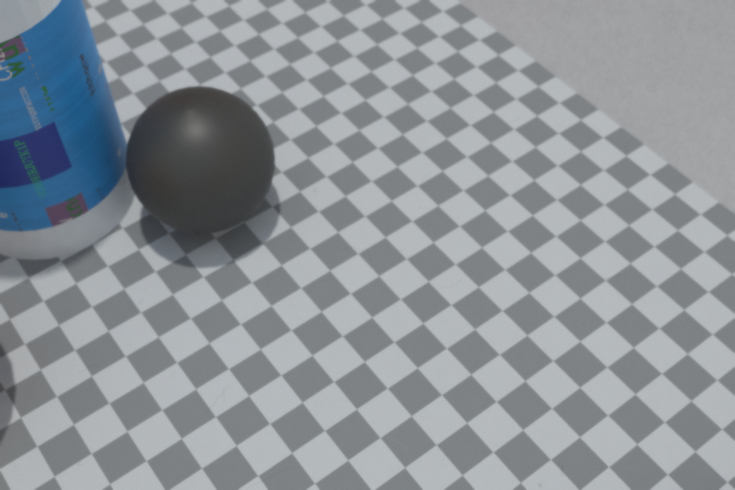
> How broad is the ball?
For the ball, the width is 46 mm.
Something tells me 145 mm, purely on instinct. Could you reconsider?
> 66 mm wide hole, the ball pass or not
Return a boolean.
True
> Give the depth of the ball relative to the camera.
Seen from the camera, the ball lies at a depth of 273 mm.
